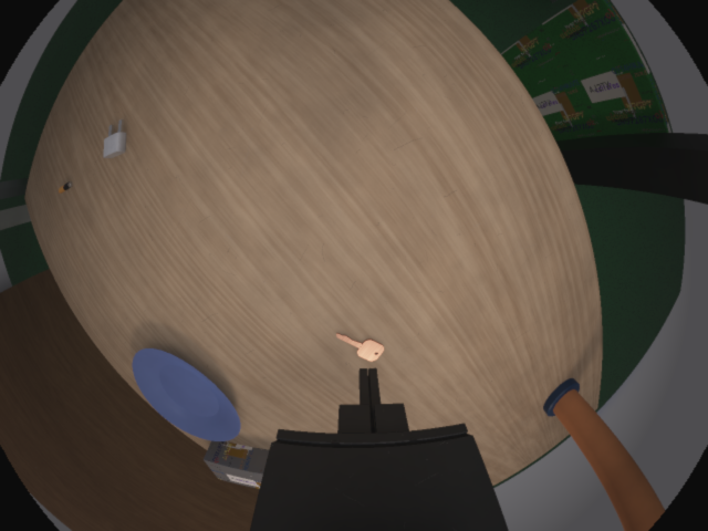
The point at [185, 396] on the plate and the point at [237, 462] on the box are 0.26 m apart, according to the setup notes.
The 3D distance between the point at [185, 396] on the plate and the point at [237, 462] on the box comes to 0.26 m.
